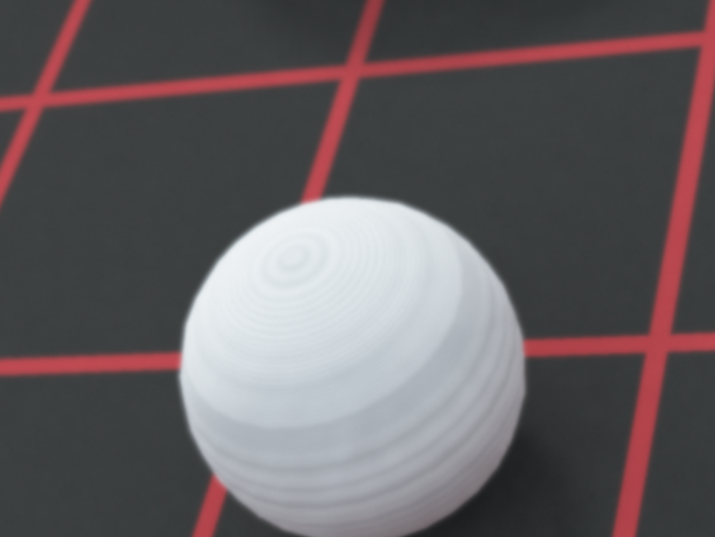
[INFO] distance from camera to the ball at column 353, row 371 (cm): 25.4
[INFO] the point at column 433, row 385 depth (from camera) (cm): 25.6
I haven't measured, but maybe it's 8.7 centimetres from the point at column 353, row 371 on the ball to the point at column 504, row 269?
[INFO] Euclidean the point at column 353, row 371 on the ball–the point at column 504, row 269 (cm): 6
